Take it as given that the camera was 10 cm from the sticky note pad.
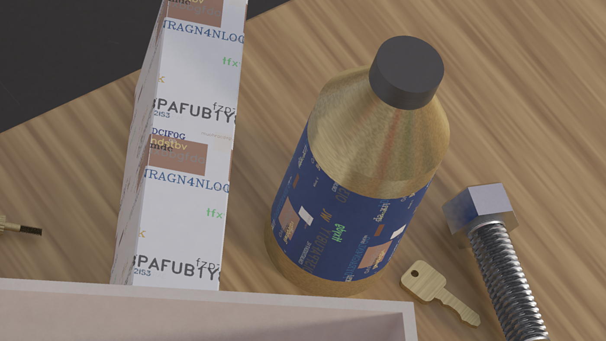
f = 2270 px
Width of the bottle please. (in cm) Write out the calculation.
Distance ≈ 100.9 cm
Edges: (302, 134), (423, 195)
Span in pixels = √((423 − 302)² + (195 − 134)²) = 136 px
Physical span = distance × span in pixels / focal length = 100.9 × 136 / 2270 = 6.0 cm
